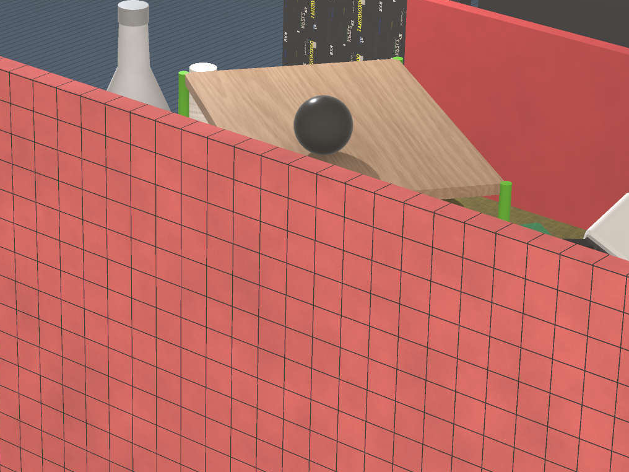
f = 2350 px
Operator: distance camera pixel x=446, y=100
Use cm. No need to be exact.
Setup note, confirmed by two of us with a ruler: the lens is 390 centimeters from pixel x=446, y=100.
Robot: 390 centimeters
